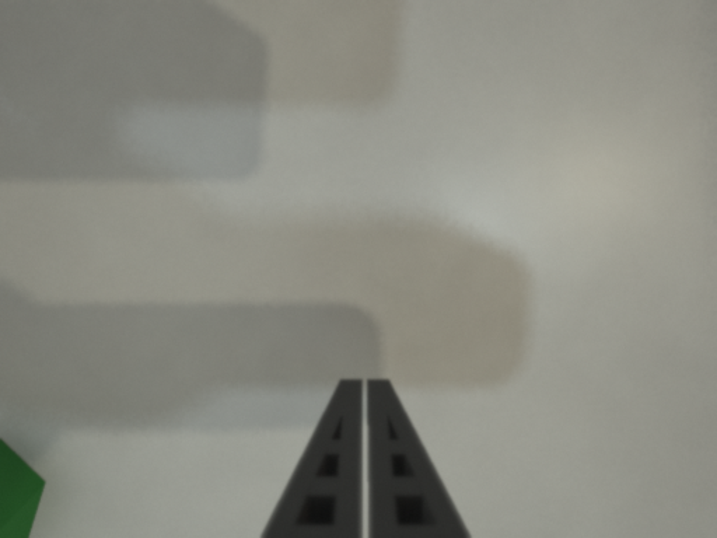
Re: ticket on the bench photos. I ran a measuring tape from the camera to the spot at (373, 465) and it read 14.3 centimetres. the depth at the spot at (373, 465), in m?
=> 0.143 m
